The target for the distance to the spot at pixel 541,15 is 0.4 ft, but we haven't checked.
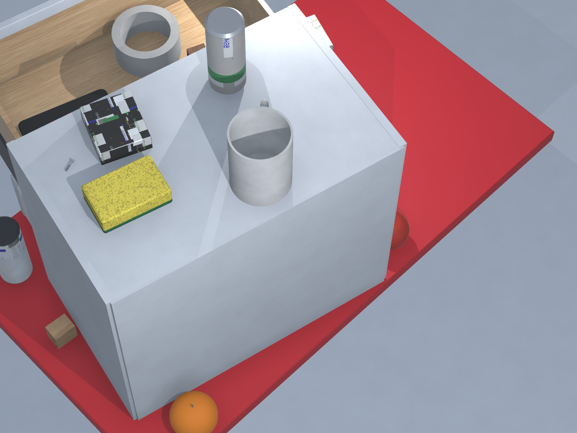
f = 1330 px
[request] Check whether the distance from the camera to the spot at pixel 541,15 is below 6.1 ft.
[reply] No.
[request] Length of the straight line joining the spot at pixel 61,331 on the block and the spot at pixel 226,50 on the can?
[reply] 1.9 ft.
